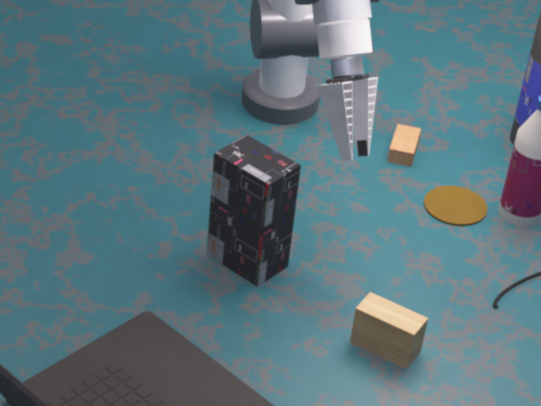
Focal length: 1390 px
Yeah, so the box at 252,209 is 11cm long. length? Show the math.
Real size = 11.0 cm (as stated)
There's nothing to calculate: the length is 11.0 cm.
